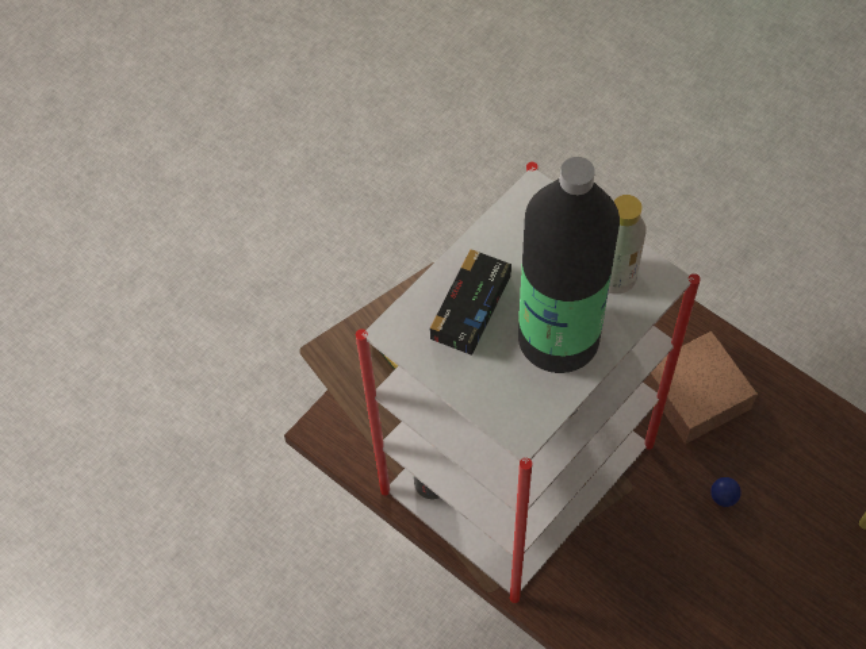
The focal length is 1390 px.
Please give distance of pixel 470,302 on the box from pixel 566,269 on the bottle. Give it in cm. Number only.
22
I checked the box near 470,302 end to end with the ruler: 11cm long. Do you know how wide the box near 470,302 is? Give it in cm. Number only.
5
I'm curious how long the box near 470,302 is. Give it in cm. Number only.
11
